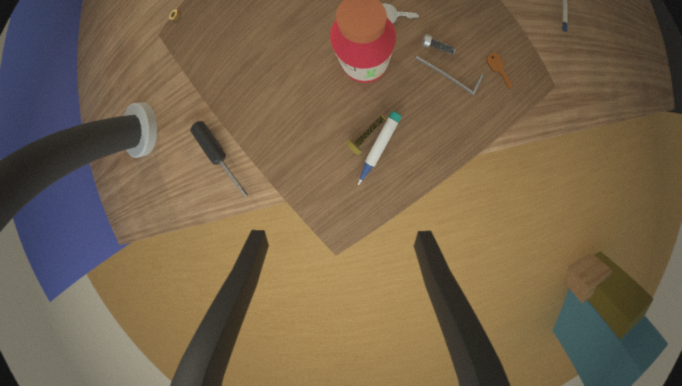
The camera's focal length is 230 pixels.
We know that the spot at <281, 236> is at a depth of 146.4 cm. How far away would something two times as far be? 292.8 cm
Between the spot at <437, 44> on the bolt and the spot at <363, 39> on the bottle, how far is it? 17.8 cm
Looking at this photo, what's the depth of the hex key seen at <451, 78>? 28 cm
